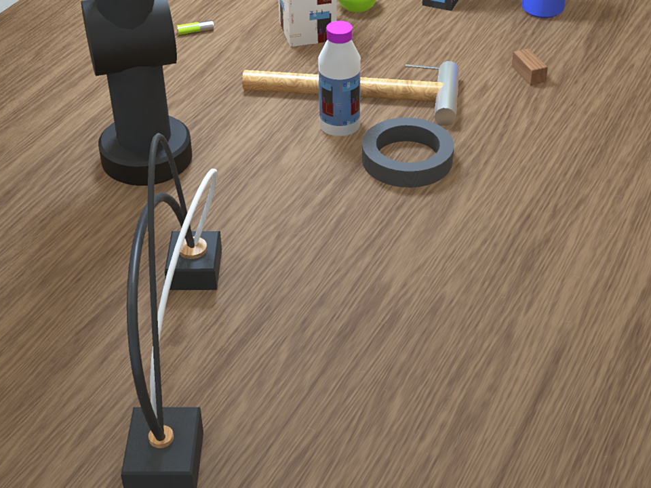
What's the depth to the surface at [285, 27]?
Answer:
155.1 cm
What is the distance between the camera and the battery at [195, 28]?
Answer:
156.5 cm
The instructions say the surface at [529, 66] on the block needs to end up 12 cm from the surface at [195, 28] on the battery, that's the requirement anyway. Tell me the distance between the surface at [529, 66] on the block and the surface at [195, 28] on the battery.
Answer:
46.6 cm
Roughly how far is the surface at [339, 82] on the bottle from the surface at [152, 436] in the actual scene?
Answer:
53.6 cm
